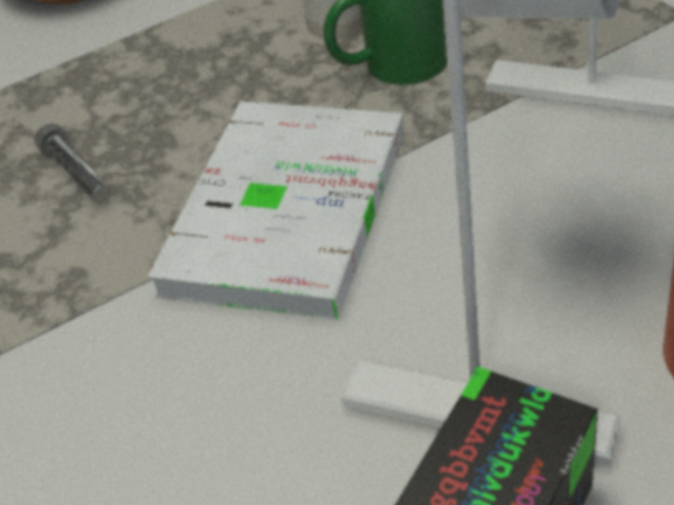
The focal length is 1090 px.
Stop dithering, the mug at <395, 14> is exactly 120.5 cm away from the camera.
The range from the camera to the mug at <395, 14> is 120.5 cm.
